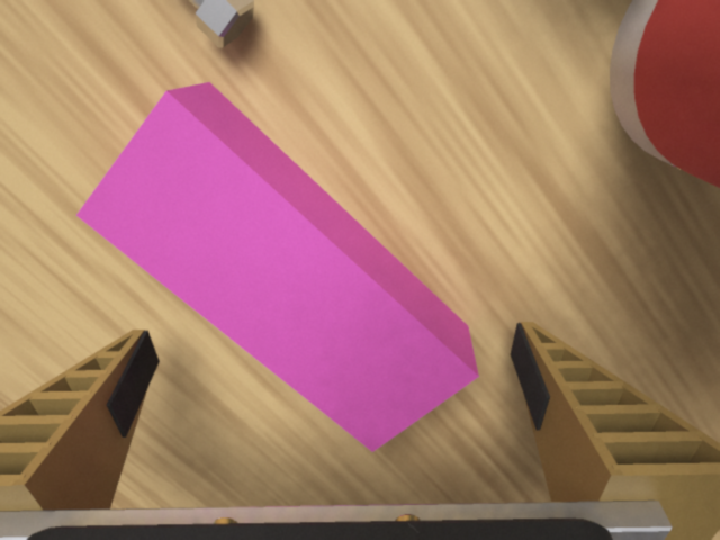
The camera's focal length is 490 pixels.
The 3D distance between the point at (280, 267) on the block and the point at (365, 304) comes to 0.024 meters.
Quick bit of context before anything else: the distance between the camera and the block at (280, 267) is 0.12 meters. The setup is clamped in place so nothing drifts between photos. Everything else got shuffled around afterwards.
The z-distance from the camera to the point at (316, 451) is 0.178 meters.
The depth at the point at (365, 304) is 0.122 meters.
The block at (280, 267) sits 0.12 meters from the camera.
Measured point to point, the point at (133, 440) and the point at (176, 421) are 0.021 meters apart.
